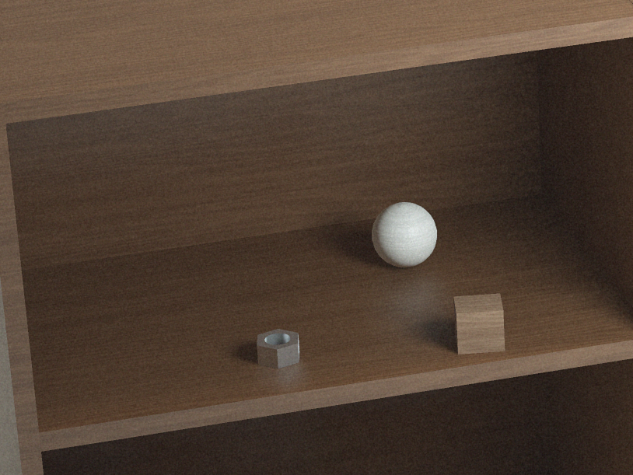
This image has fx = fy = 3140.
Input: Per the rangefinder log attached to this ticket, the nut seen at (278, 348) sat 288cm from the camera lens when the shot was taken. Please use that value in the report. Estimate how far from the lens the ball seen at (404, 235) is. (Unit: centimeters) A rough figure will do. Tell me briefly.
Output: It's 303cm away.
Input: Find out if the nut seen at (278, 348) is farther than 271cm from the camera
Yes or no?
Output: yes
